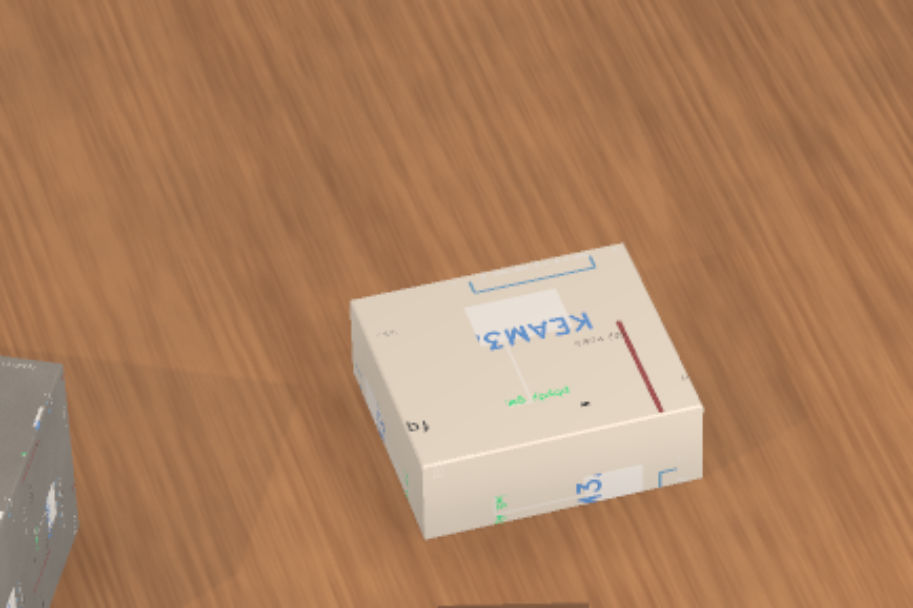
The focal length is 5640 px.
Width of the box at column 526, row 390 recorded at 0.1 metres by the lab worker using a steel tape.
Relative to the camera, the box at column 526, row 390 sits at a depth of 1.81 metres.
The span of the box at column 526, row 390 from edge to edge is 0.1 metres.
